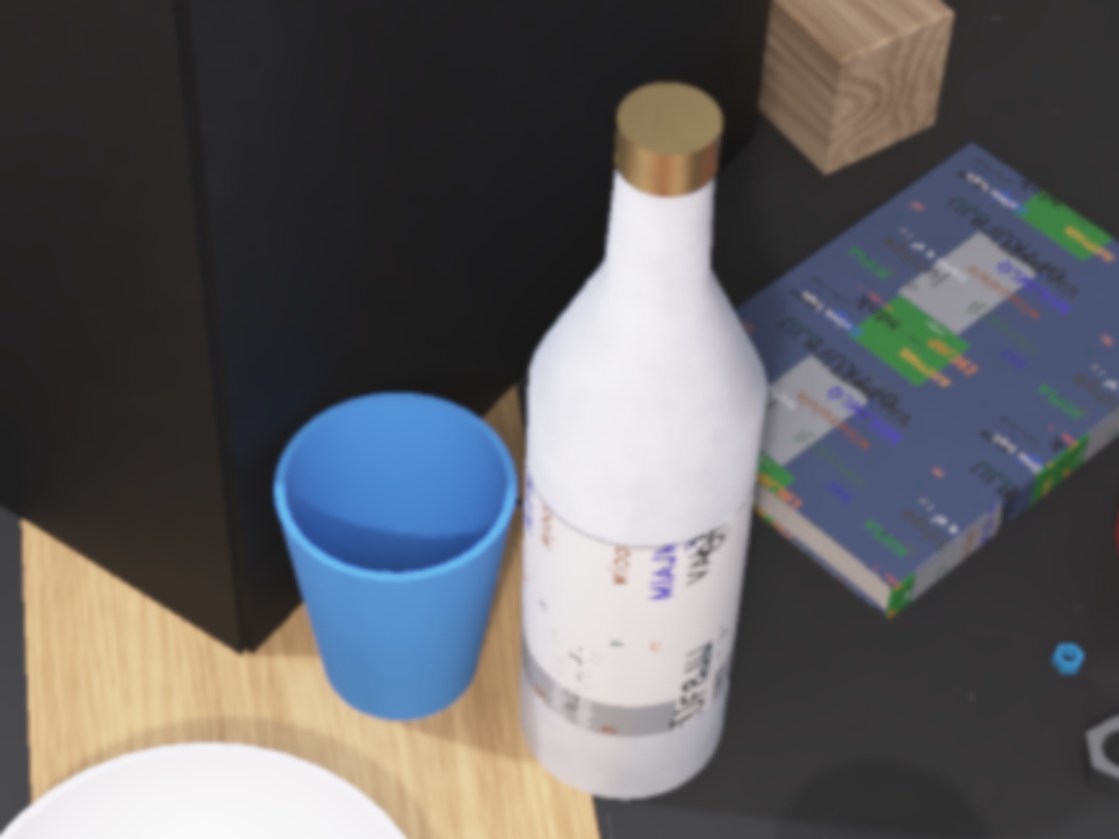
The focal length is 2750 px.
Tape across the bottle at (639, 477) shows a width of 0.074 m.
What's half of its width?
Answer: 0.037 m
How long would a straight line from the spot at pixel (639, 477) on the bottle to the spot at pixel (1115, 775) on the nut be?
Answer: Around 0.255 m
